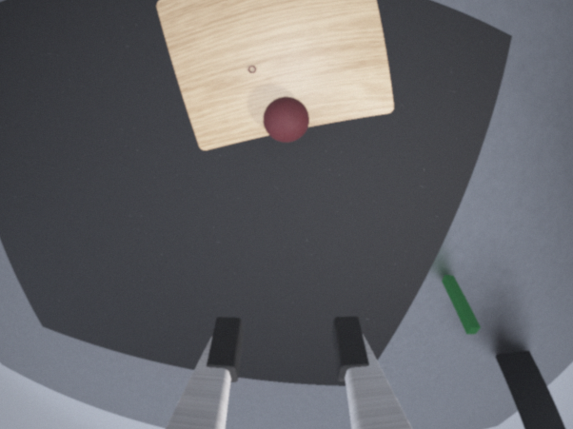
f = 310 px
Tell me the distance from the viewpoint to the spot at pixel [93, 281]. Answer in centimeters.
56.3 centimetres

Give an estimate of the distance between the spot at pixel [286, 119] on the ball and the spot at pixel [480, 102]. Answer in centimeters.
28.6 centimetres

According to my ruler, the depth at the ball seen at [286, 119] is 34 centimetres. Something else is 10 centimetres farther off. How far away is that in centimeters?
44 centimetres

